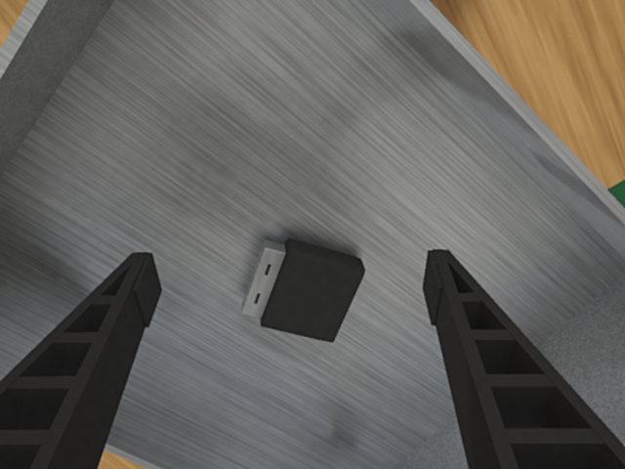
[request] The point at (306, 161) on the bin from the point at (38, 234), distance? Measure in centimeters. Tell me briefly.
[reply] 10.7 centimetres
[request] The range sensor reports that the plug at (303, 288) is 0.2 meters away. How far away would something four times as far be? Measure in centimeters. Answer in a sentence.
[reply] That would be 80 centimetres.
